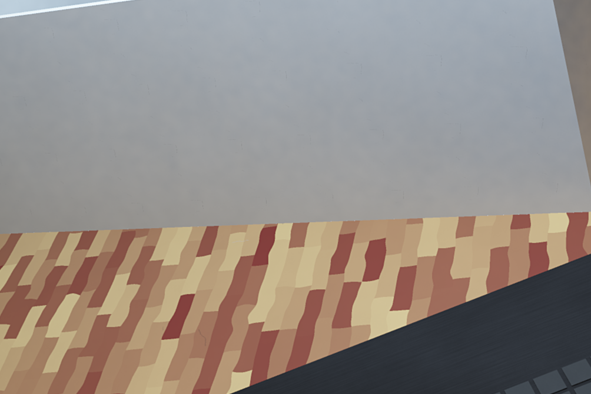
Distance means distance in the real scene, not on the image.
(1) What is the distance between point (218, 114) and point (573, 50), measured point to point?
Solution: 27.1 cm
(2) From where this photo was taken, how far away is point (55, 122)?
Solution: 91 cm
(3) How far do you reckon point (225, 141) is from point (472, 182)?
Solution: 19.6 cm
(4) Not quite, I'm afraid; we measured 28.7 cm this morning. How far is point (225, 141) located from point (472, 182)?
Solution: 28.7 cm
